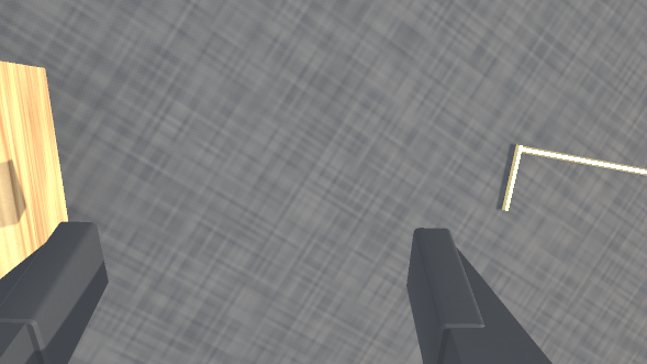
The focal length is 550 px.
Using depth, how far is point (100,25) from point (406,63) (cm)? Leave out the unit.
11.8

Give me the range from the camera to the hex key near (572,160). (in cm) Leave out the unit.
24.5

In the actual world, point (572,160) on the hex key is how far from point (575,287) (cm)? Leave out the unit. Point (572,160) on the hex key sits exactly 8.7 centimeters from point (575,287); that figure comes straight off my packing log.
8.7

